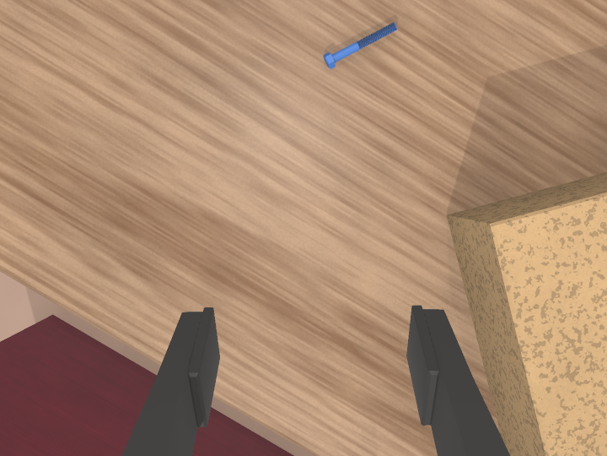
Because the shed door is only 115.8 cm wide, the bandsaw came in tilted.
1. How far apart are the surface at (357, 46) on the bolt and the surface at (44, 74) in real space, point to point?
10.8 cm
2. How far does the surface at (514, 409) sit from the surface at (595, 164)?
8.9 cm
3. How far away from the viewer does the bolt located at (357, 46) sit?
18.7 cm
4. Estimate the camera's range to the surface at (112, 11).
18.9 cm
